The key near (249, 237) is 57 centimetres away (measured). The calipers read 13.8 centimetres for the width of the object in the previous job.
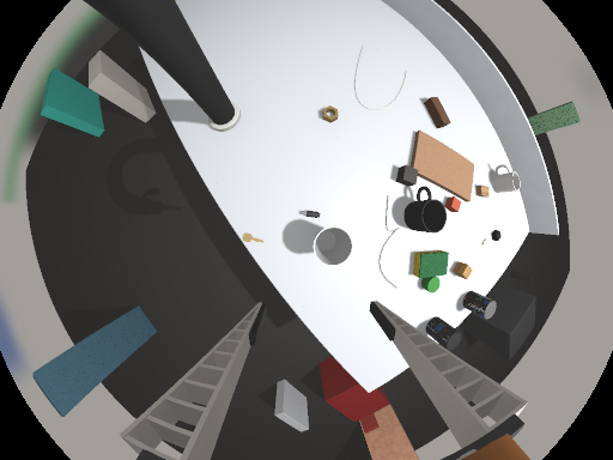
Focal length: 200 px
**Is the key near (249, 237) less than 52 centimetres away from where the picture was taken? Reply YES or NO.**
NO.

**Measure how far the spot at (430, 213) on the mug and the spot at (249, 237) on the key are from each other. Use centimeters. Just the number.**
56.4

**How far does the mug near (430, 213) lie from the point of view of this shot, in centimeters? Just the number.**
57.2

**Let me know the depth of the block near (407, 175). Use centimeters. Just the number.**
53.9

